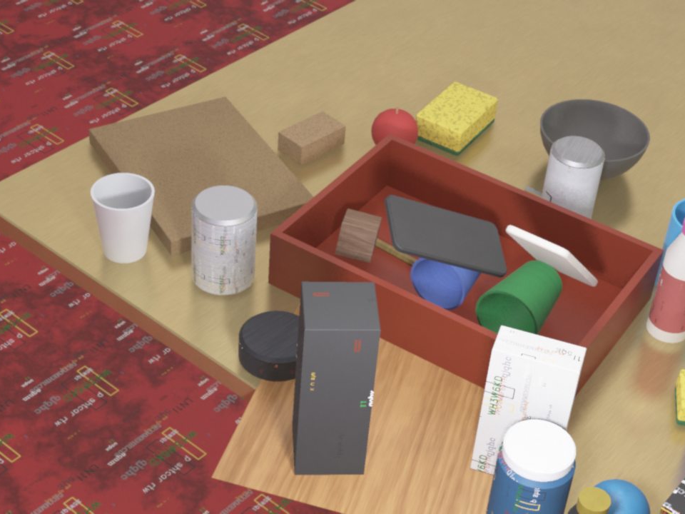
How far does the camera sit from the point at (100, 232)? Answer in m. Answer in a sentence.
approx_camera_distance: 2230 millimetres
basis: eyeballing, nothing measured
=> In camera coordinates, the point at (100, 232) has a depth of 1.64 m.
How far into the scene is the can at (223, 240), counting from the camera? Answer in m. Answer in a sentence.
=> The can at (223, 240) sits 1.57 m from the camera.
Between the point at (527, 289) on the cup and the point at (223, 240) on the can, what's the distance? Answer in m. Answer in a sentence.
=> Between the point at (527, 289) on the cup and the point at (223, 240) on the can, the distance is 0.34 m.
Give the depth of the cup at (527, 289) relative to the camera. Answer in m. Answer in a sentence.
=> The camera is separated from the cup at (527, 289) by 1.55 m.
